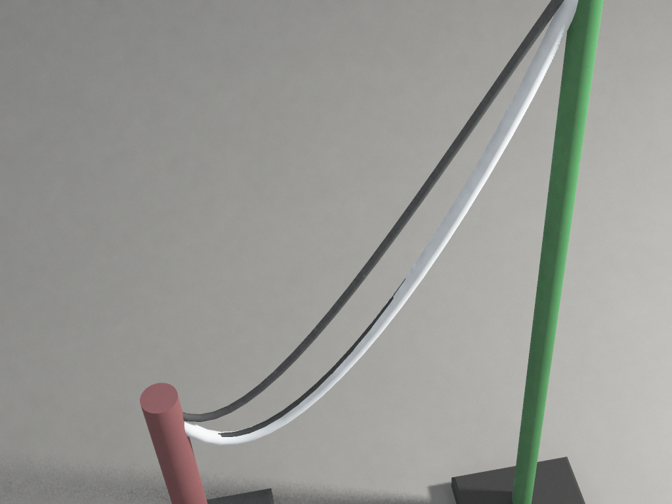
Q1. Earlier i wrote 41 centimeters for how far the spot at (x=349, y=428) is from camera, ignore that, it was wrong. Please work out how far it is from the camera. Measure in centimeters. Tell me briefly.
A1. Somewhere near 75.9 cm.

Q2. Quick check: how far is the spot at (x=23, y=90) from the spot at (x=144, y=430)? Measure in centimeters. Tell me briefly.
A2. I get 46.5 cm.

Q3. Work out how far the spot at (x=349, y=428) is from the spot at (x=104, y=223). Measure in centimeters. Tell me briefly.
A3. Just about 31.4 cm.

